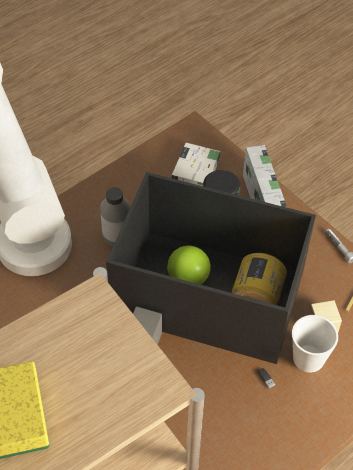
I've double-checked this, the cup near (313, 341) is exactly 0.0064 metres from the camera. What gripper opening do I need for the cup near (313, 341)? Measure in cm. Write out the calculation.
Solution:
0.0064 metres can't be right, so I'll go by the picture.
Depth: about 148.8 cm
Endpoints: (292, 344), (337, 342)
Size in the image = sqrt((337 - 292)^2 + (344 - 342)^2) = 45 px
Focal length: about 910 px
Real size = depth * size in the image / focal length = 148.8 * 45 / 910 = 7.4 cm
